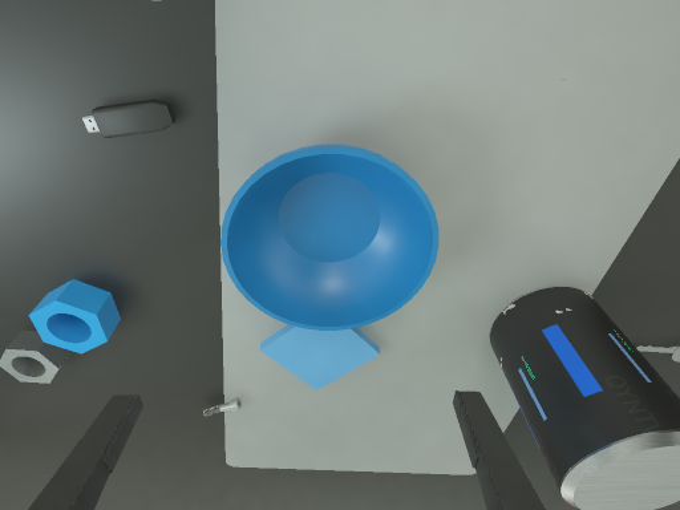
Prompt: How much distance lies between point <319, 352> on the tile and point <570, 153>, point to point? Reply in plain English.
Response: Roughly 0.196 meters.

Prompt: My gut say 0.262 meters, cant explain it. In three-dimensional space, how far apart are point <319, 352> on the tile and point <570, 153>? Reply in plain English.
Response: My estimate is 0.196 meters.

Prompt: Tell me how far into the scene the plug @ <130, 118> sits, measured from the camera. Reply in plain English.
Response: Around 0.186 meters.

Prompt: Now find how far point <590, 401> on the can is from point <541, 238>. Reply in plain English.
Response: It comes to 0.094 meters.

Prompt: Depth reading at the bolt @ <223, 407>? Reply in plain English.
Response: 0.311 meters or so.

